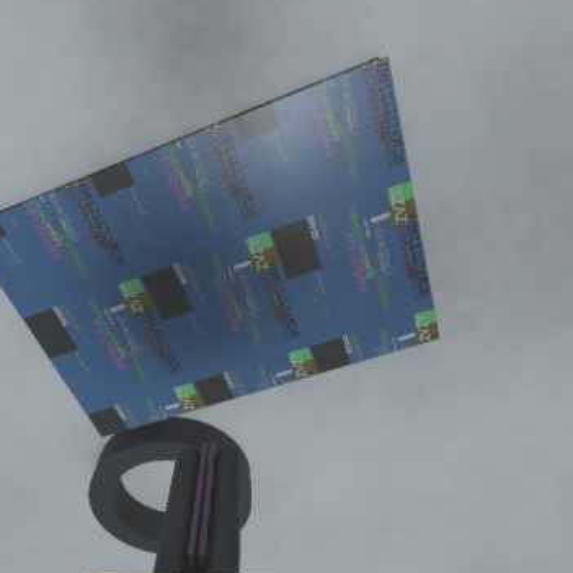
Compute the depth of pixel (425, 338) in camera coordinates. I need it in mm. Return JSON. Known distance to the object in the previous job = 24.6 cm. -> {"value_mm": 259}
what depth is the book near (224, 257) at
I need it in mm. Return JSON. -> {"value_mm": 229}
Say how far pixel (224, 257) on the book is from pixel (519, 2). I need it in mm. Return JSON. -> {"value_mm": 161}
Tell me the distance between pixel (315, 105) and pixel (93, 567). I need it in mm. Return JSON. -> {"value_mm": 367}
